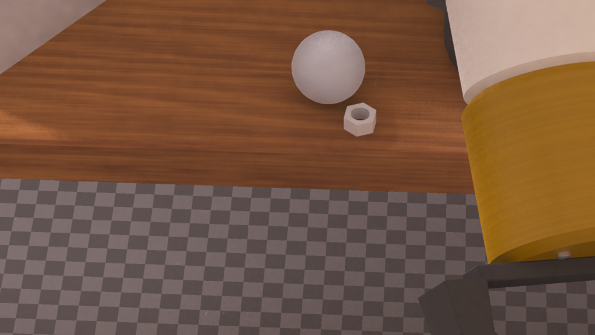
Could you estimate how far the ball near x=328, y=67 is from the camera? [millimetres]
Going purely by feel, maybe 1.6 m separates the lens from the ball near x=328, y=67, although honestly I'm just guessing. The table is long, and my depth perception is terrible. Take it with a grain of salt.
That's 1420mm.
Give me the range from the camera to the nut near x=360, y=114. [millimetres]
1437mm from the camera.
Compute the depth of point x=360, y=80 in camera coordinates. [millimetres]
I'd estimate 1433mm.
